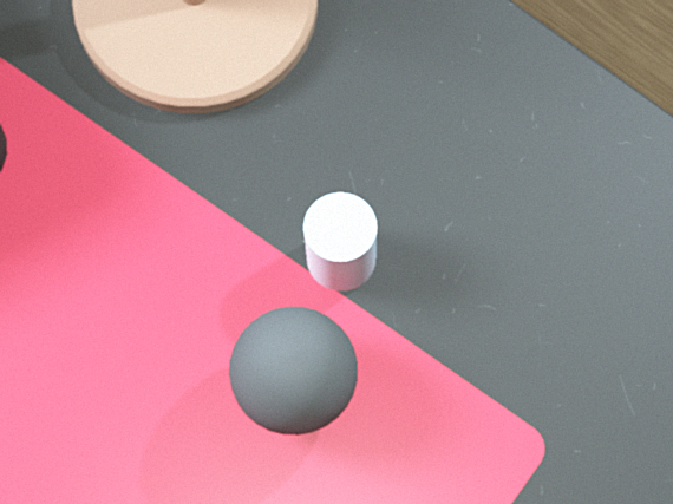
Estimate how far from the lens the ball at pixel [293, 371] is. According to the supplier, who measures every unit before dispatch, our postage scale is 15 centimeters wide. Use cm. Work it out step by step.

Actual span: about 5.5 cm
Edges: (229, 370), (357, 370)
Span in the image = 357 - 229 = 128 px
Focal length: about 1620 px
Distance from the camera = focal length * actual span / span in the image = 1620 * 5.5 / 128 = 69.6 cm
